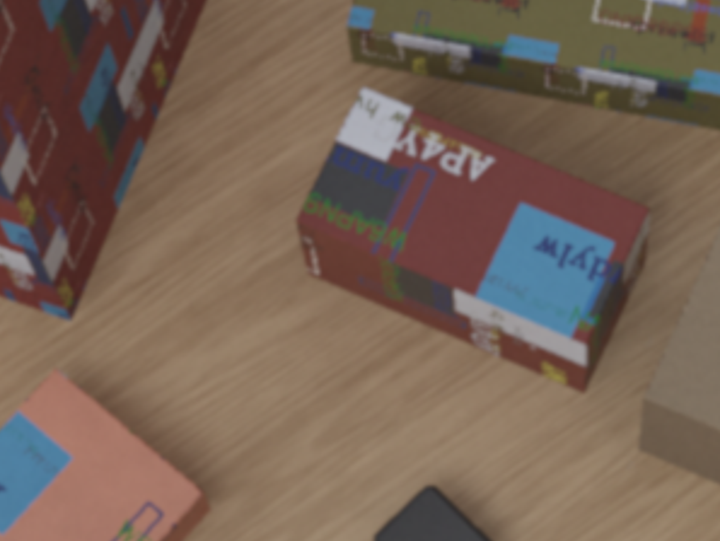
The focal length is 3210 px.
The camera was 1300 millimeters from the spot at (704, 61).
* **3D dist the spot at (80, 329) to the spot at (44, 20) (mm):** 212
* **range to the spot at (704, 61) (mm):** 1300
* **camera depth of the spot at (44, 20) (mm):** 1142
